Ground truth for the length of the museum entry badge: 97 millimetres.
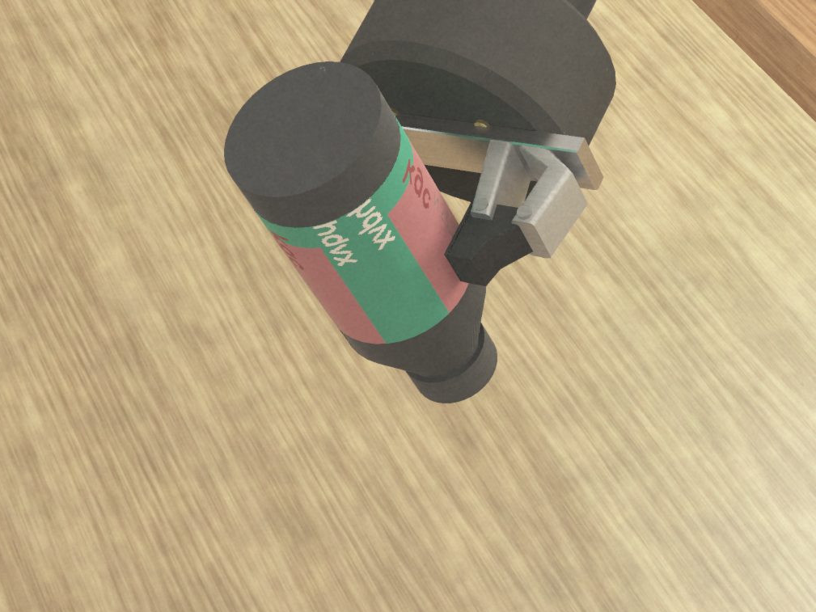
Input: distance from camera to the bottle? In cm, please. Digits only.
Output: 57.6
